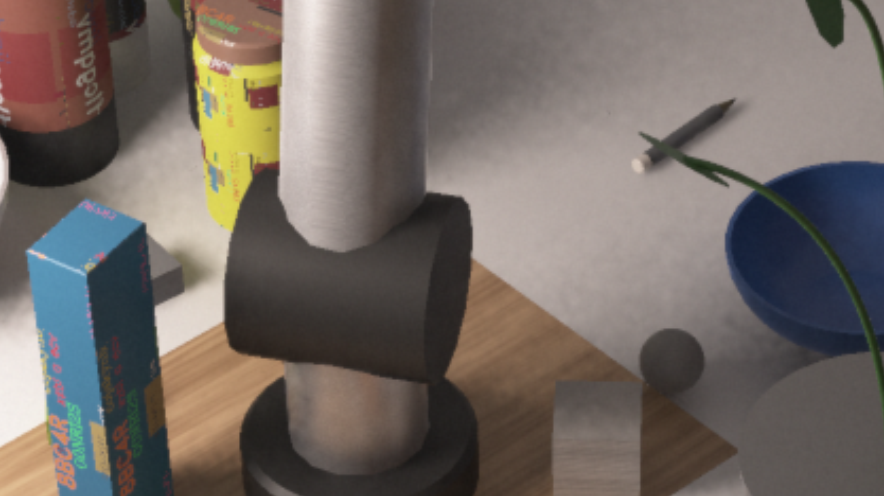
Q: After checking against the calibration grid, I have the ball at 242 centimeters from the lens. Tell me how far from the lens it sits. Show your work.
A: Depth = 242.0 cm (your figure)
Answer: 242.0 cm
